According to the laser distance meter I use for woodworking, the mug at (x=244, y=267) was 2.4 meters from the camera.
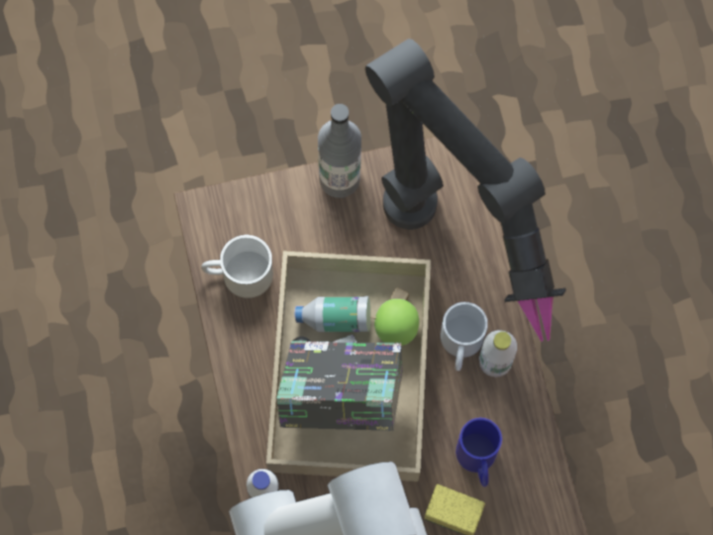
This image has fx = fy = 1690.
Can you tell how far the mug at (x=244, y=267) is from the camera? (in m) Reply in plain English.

According to the information above, 2.4 meters.

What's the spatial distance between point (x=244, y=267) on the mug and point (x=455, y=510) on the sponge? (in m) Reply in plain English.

0.5 meters

